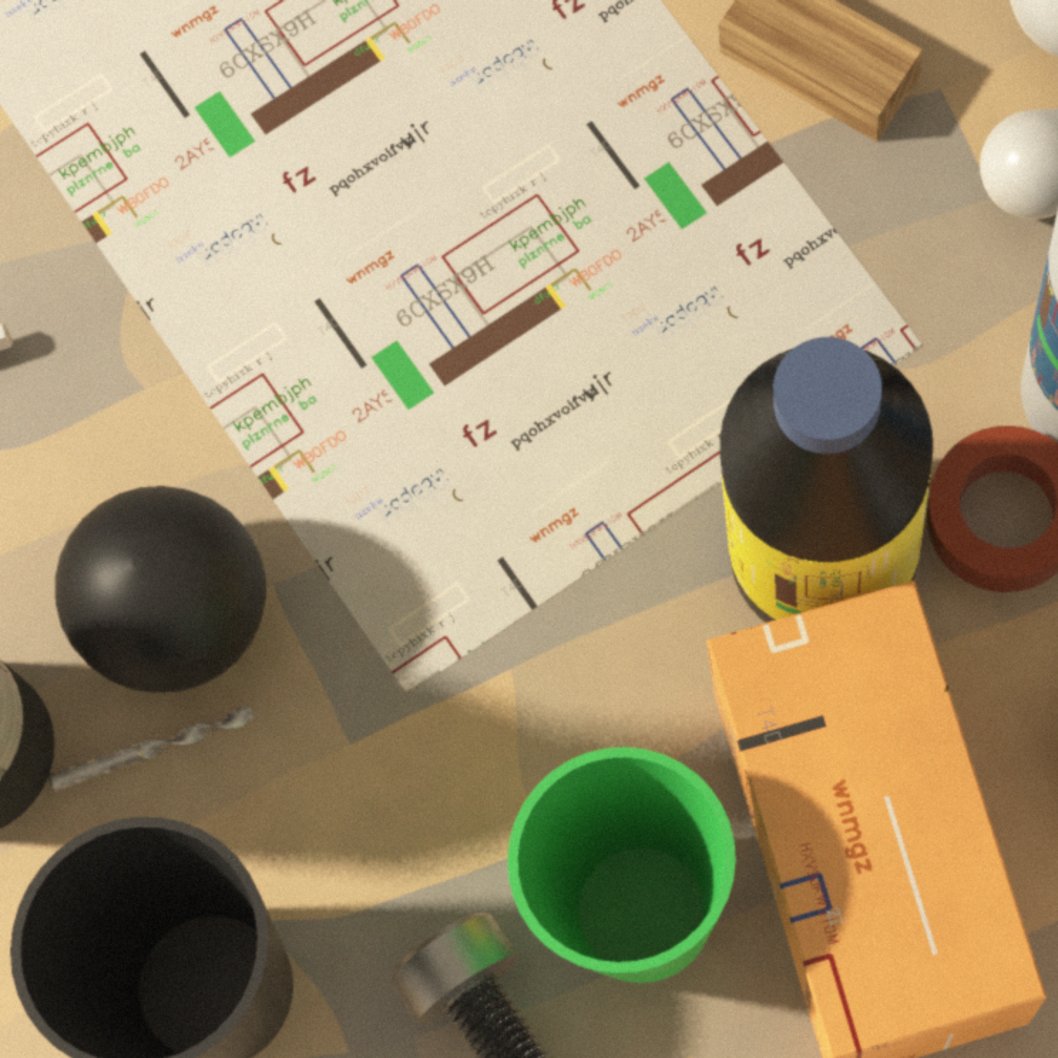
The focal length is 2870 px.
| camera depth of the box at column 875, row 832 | 86 cm. |
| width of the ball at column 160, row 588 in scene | 6 cm. |
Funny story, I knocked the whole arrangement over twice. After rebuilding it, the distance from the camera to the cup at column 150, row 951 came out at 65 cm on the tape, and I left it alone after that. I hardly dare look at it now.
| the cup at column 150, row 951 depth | 65 cm. |
